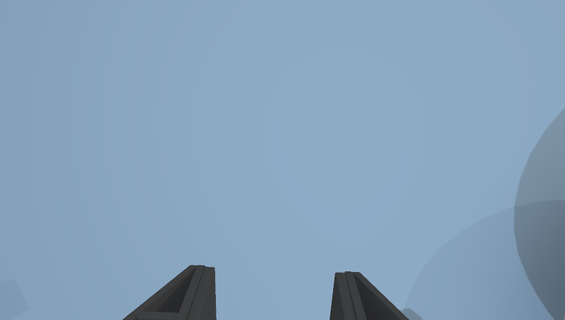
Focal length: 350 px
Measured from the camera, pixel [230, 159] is 15.5 centimeters away.
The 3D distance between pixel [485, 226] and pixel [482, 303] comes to 3.6 centimeters.
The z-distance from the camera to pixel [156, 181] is 16.1 centimeters.
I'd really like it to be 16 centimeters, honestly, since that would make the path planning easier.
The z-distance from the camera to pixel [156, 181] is 16.1 centimeters.
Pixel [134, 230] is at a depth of 16.6 centimeters.
